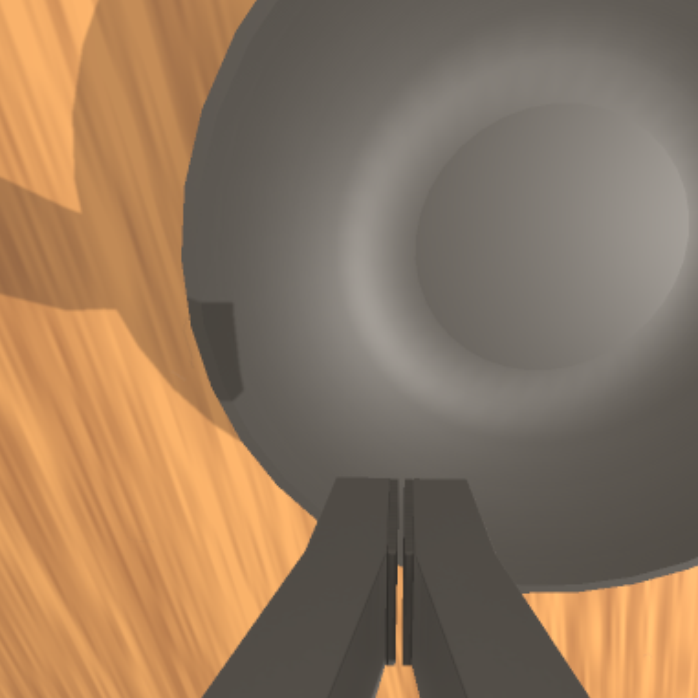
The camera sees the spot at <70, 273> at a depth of 18.2 cm.
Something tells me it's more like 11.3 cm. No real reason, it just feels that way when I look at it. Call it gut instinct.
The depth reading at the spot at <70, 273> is 18.2 cm.
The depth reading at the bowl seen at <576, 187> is 15.8 cm.
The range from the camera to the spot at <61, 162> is 16.8 cm.
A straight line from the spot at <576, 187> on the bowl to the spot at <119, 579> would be 20.6 cm long.
